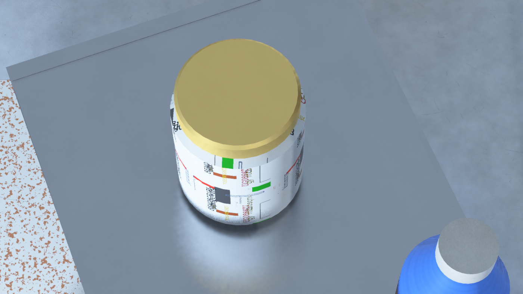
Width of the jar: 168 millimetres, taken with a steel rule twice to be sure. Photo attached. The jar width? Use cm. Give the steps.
Real size ~ 16.8 cm, as given
So the width is 16.8 cm.
